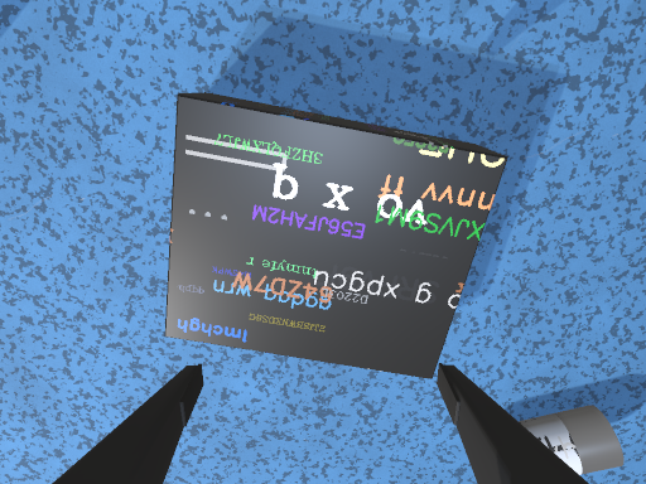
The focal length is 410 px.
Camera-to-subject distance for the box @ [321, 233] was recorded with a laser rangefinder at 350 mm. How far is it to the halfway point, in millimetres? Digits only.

175

